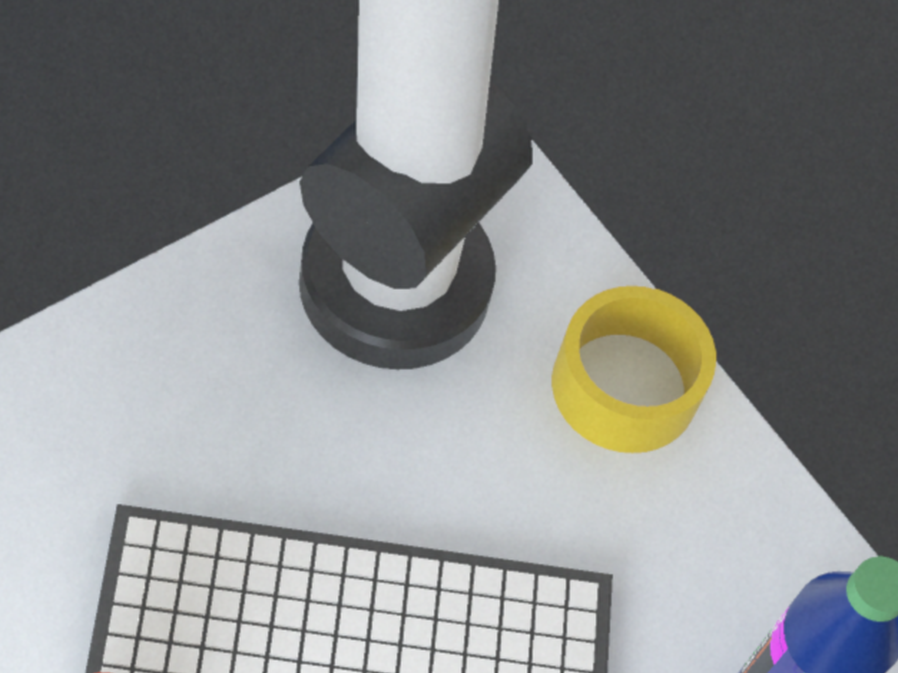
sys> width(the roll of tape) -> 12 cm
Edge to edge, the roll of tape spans 12 cm.
